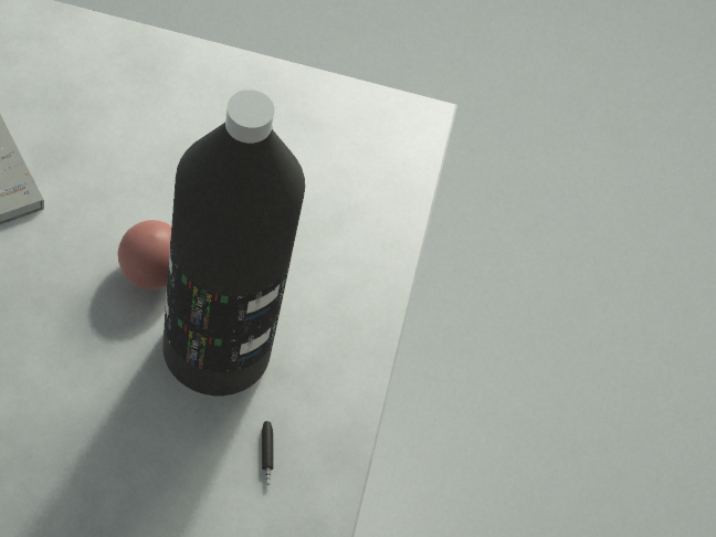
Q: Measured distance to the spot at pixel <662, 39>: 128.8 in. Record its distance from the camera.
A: 128.8 in
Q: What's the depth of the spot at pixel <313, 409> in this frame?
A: Roughly 61.6 in
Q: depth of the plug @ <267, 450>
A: Roughly 59.8 in
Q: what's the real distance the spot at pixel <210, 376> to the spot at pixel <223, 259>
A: Roughly 9 in
